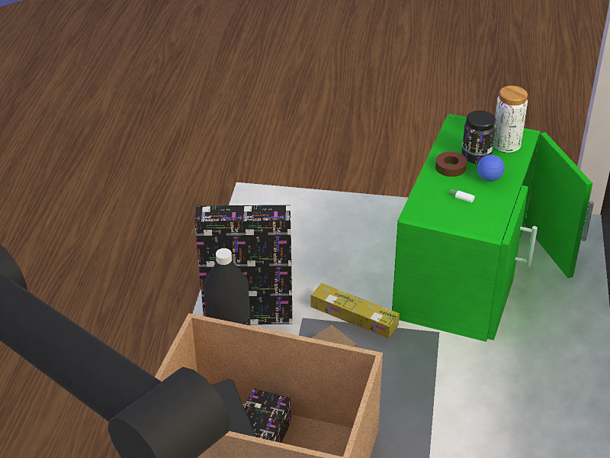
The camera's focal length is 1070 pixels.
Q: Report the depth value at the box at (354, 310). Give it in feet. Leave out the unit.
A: 7.6
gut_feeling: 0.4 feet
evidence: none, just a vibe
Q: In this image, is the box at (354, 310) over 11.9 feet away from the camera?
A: Nope
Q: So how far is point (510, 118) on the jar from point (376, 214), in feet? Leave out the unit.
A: 1.5
